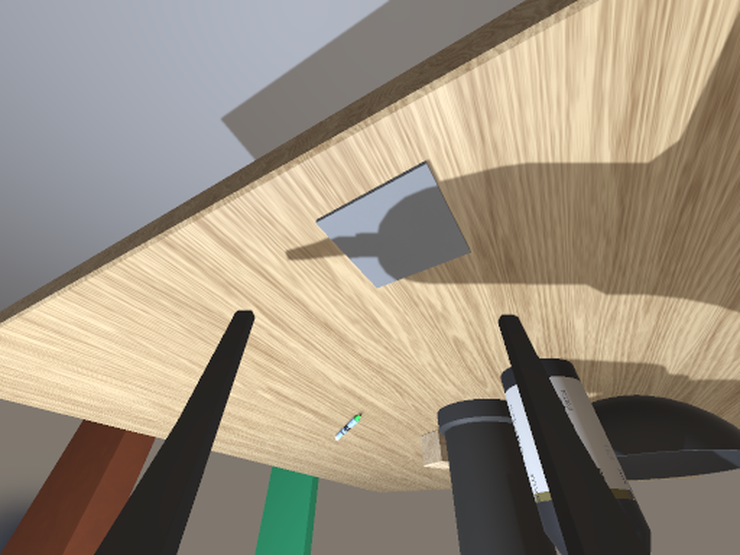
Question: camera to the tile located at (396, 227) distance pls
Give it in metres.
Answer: 0.133 metres

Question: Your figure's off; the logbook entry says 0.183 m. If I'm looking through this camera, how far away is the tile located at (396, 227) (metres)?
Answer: 0.183 metres

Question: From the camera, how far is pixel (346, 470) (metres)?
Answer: 0.87 metres

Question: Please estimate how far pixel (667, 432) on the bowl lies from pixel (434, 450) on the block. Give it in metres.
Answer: 0.321 metres

